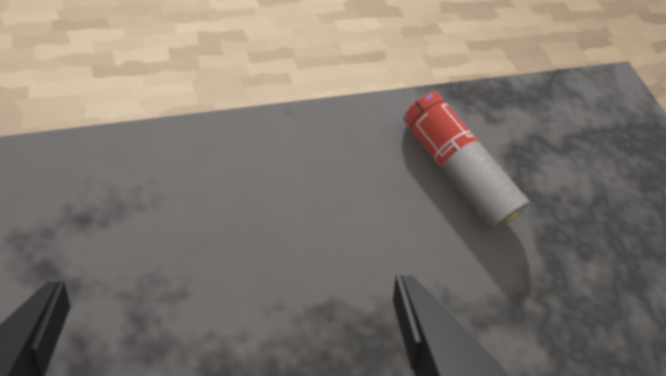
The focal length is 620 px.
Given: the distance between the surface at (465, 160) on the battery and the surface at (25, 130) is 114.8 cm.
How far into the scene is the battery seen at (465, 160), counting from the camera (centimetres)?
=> approx. 29.5 centimeters
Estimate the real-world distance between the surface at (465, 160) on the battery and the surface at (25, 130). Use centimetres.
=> 114.8 centimeters
